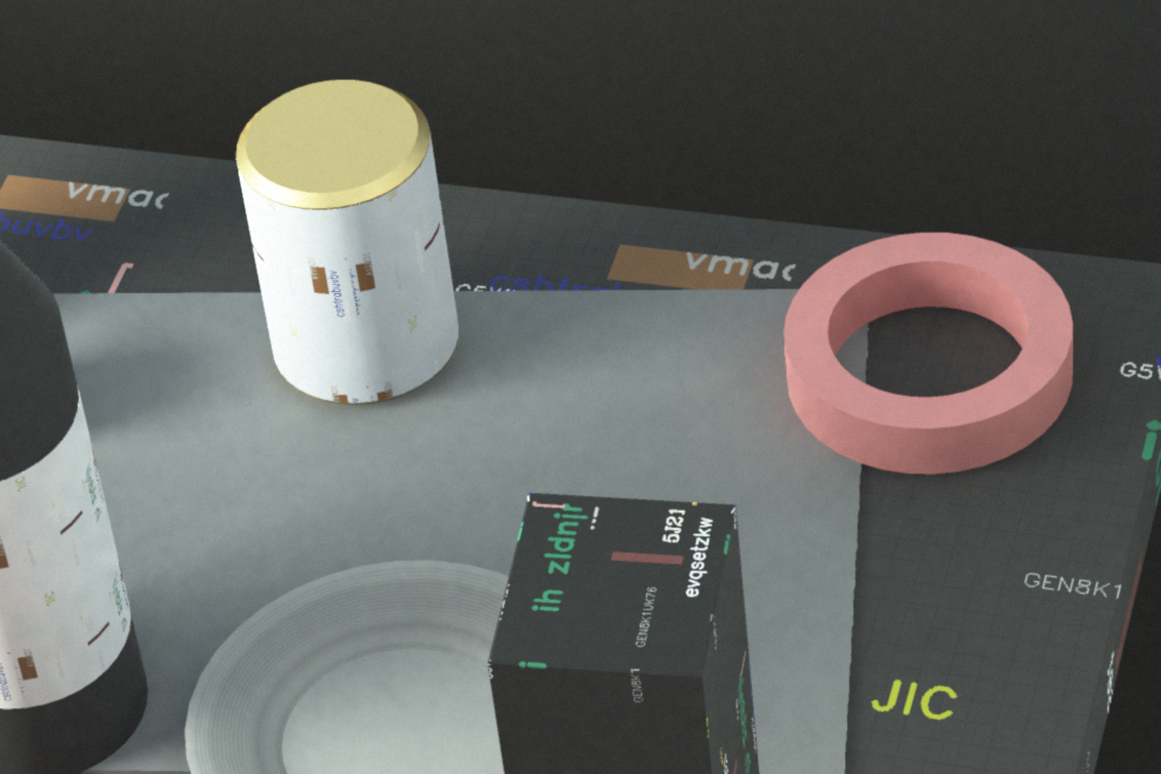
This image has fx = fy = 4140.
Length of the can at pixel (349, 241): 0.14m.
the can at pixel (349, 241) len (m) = 0.14
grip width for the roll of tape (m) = 0.12
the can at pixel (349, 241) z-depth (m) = 1.73
